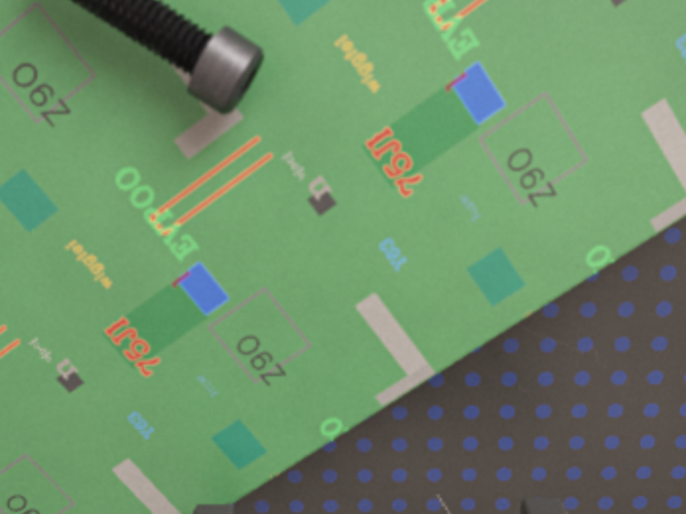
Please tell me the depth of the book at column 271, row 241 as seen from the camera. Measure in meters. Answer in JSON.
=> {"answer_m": 0.128}
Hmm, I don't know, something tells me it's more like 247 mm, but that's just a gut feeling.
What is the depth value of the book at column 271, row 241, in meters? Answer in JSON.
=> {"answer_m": 0.128}
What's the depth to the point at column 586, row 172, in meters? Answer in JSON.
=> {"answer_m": 0.123}
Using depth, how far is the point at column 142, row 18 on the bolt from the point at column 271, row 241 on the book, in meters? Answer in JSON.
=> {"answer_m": 0.042}
